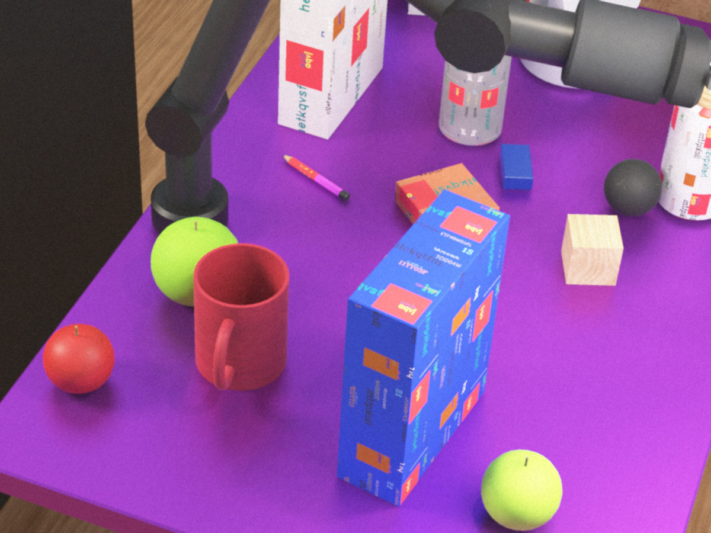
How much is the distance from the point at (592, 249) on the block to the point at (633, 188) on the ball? Roughly 0.3 feet in a straight line.
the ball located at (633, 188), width The ball located at (633, 188): about 0.2 feet.
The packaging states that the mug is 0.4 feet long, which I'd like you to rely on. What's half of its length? It works out to 0.2 feet.
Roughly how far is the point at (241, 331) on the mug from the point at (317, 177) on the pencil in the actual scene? It comes to 0.9 feet.
